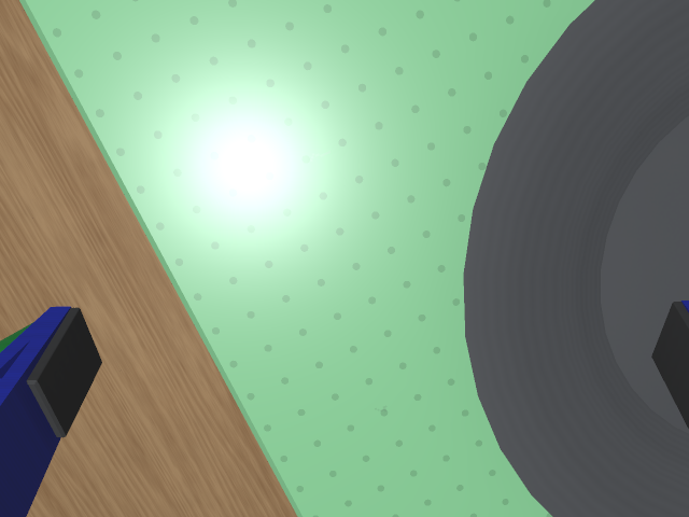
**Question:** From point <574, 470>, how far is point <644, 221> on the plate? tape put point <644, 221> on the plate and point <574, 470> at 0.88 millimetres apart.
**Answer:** I think there's been a mix-up: it looks like 71 millimetres, not 0.88 millimetres.

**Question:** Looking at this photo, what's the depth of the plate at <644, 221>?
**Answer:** 156 millimetres.

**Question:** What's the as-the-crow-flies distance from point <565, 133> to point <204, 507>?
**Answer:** 1059 millimetres.

